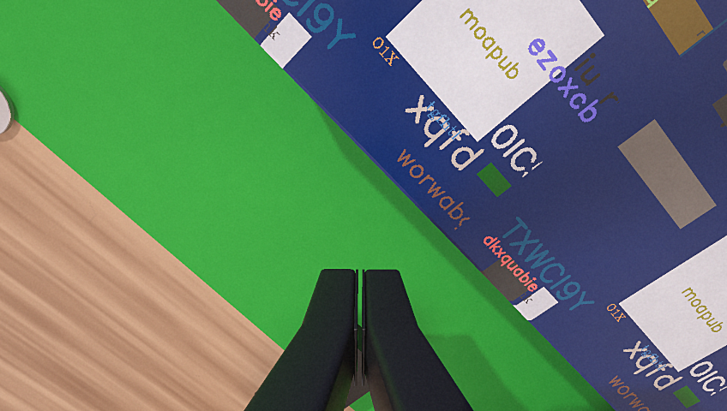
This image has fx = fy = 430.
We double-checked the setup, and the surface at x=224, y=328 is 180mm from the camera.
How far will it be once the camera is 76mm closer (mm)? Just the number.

104

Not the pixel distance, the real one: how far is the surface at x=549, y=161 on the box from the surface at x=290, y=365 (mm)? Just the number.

66

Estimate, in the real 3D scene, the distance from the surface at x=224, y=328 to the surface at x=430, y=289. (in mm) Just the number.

86

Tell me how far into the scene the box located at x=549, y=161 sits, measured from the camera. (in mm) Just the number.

91

